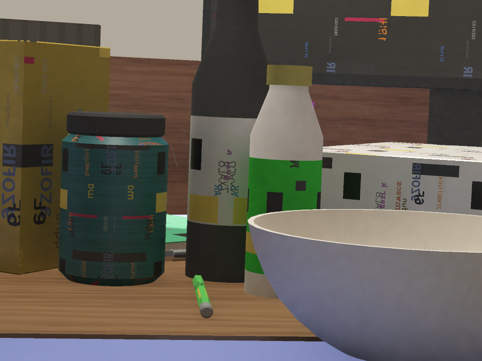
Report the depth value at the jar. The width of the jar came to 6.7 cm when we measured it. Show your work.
Real span = 6.7 cm (as stated)
Edge pixels: (60, 197), (166, 201)
Span in the image = sqrt((166 - 60)**2 + (201 - 197)**2) = 106 px
Focal length ~ 1130 px
Distance from the camera = focal length * real span / span in the image = 1130 * 6.7 / 106 = 71.4 cm
